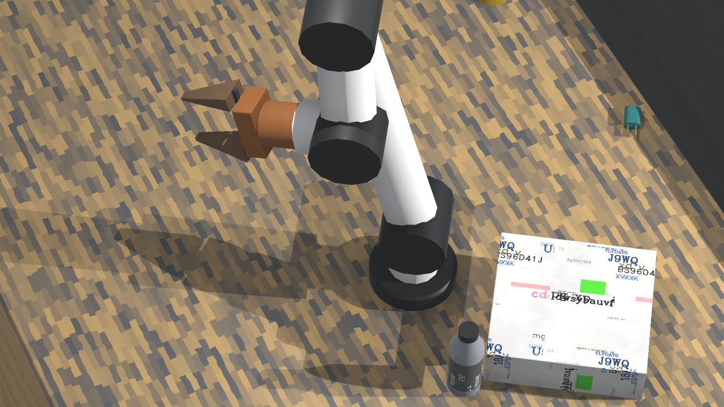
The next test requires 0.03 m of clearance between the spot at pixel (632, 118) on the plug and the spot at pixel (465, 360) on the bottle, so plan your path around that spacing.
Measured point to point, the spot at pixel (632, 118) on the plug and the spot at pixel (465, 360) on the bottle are 0.59 m apart.
